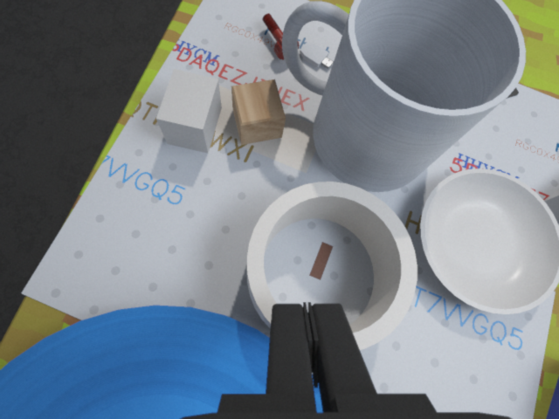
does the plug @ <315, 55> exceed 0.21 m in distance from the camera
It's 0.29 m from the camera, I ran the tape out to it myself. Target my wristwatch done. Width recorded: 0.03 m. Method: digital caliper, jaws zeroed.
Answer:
Yes
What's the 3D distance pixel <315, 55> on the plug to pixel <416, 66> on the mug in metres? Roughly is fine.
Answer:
0.07 m
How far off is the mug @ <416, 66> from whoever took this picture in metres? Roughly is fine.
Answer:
0.26 m from the camera.
